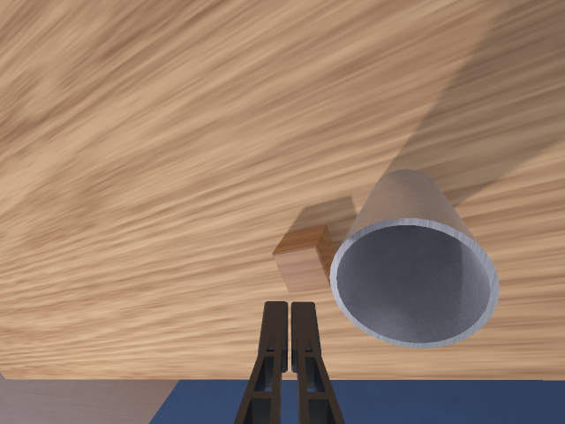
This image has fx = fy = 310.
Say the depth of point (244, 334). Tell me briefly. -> That's 326 millimeters.
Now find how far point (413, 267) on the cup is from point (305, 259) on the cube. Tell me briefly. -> Somewhere around 71 millimeters.
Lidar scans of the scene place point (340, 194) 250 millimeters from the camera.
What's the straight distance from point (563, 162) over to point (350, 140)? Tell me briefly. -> It comes to 132 millimeters.
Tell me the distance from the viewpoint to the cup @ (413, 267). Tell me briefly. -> That's 200 millimeters.
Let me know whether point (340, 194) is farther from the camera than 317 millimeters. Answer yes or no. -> No.
